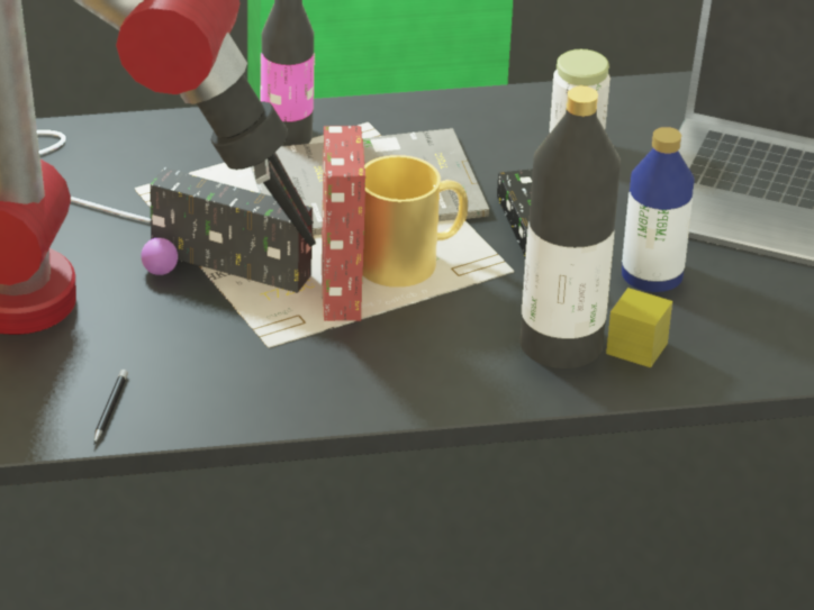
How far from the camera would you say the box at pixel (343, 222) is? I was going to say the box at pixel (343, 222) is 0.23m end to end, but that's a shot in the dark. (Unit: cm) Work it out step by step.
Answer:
True size ≈ 20.8 cm
Edge pixels: (341, 321), (345, 126)
Apparent size = √((345 - 341)² + (321 - 126)²) = 195 px
Focal length ≈ 2920 px
Depth = focal length · true size / apparent size = 2920 · 20.8 / 195 = 311.5 cm
